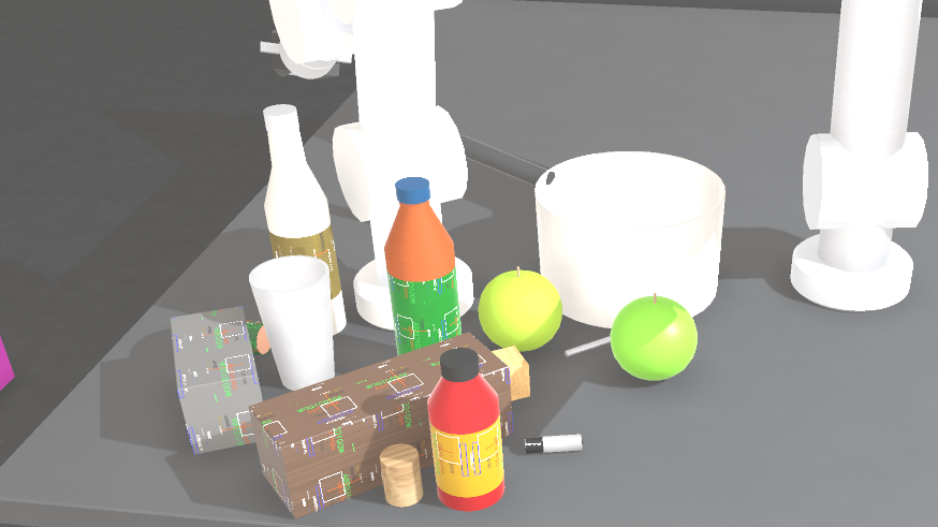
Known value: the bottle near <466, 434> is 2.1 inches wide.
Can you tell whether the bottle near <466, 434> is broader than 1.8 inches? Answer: Yes
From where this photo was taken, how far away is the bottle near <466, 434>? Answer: ~34.8 inches
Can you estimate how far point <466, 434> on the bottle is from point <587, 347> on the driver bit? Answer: ~10.7 inches
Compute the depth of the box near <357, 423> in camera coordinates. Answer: ~35.8 inches
